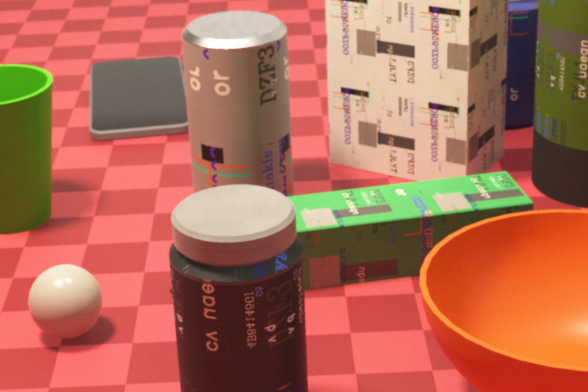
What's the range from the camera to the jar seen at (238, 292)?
Looks like 551 mm.
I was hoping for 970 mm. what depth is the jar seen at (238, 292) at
551 mm.
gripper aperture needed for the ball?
roughly 39 mm
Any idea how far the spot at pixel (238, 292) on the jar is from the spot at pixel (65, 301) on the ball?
Estimated: 149 mm.
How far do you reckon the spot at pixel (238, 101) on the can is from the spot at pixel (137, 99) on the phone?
~238 mm
